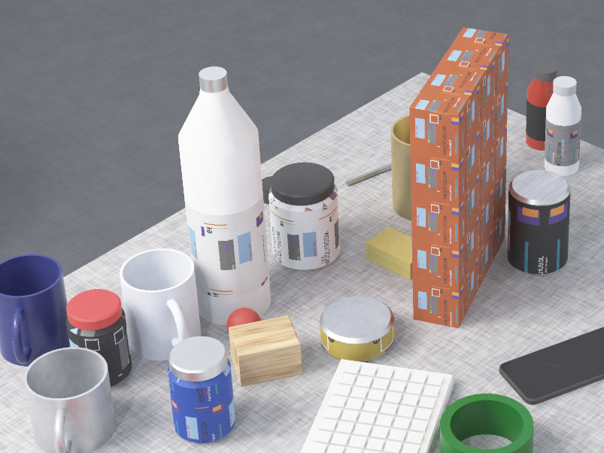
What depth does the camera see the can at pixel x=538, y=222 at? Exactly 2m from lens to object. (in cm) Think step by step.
Distance from the camera = 200.0 cm (from the question)
Answer: 200.0 cm
